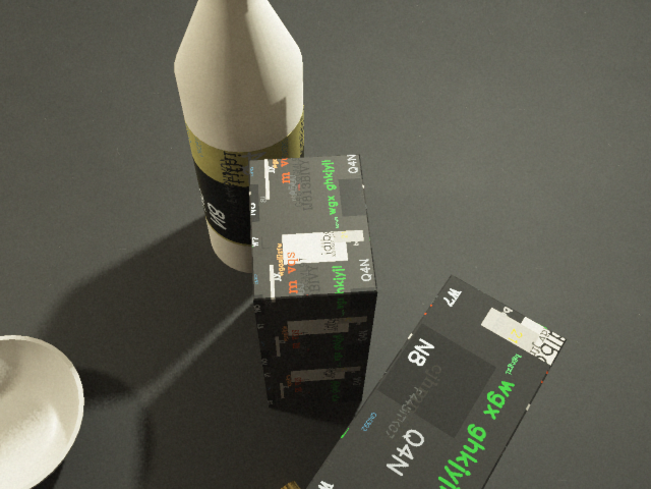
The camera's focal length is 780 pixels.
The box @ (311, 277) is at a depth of 414 mm.
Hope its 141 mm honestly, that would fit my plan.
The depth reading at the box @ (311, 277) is 414 mm.
